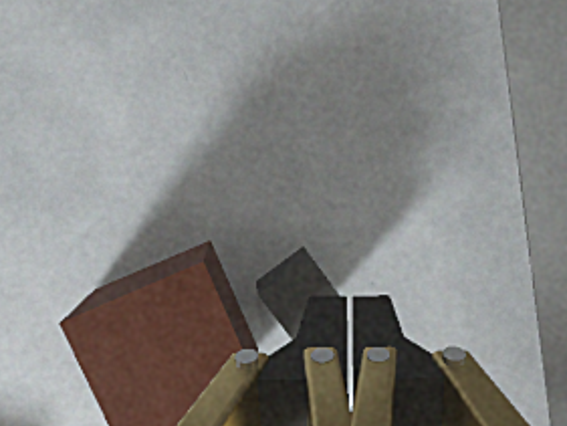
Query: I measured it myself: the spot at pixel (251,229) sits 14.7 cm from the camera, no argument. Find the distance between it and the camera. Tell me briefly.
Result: In camera coordinates, the spot at pixel (251,229) has a depth of 14.7 cm.
